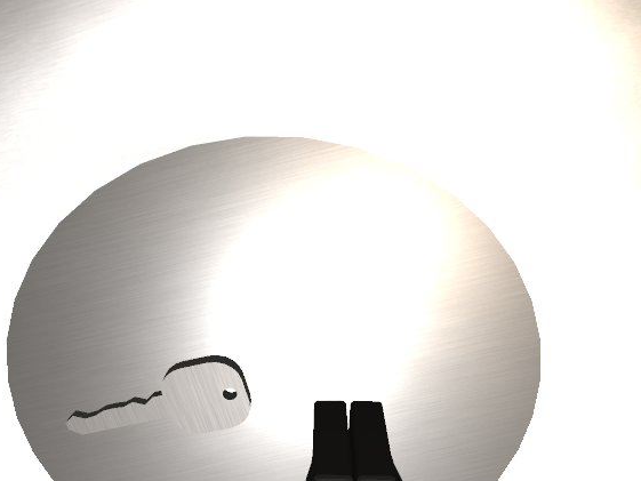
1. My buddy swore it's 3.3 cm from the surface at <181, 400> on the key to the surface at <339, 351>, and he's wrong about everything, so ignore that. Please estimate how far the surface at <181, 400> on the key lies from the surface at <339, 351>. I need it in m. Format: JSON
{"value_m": 0.046}
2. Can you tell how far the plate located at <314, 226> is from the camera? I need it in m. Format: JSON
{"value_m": 0.129}
